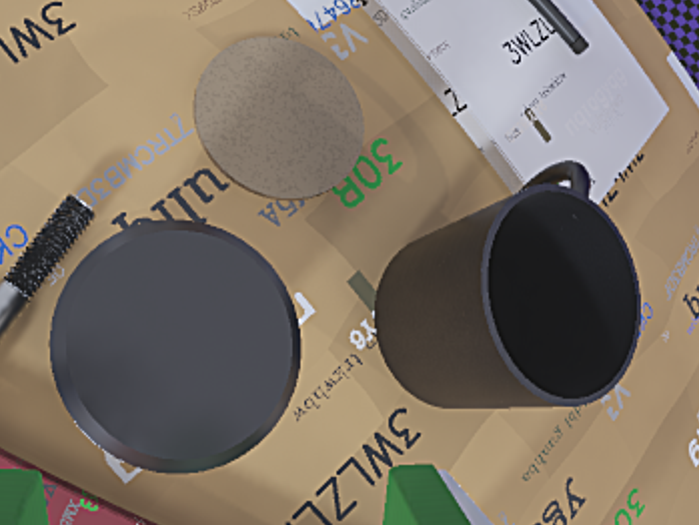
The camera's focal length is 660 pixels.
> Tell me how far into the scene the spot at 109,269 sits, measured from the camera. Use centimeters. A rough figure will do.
16
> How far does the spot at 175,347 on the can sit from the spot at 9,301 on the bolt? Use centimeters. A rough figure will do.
12
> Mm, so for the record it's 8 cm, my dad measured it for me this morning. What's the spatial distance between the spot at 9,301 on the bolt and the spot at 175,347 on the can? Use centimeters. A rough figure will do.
8
